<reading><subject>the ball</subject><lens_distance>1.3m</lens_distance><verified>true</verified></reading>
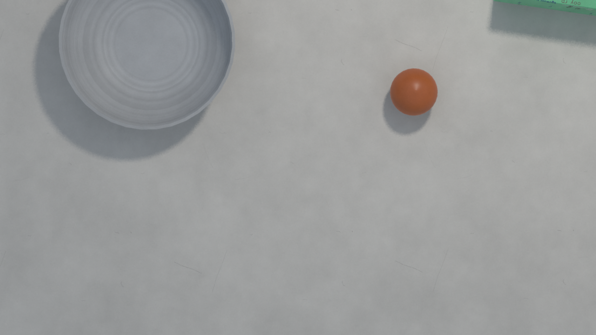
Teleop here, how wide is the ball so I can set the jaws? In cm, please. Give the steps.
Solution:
Depth = 130.0 cm (given)
Edges: (390, 92), (437, 92)
Apparent size = 437 - 390 = 47 px
Focal length ≈ 1520 px
Real size = depth × apparent size / focal length = 130.0 × 47 / 1520 = 4.0 cm
